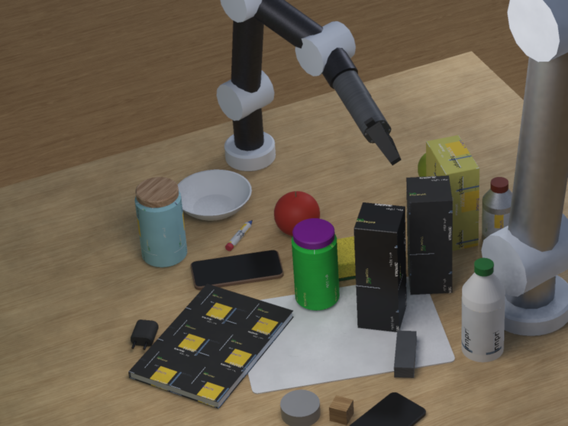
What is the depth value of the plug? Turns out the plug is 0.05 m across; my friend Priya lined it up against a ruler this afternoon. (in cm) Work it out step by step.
True size = 5.0 cm (as stated)
Edges: (133, 331), (153, 339)
Apparent size = √((153 − 133)² + (339 − 331)²) = 22 px
Focal length ≈ 1730 px
Depth = focal length × true size ÷ apparent size = 1730 × 5.0 ÷ 22 = 393.2 cm
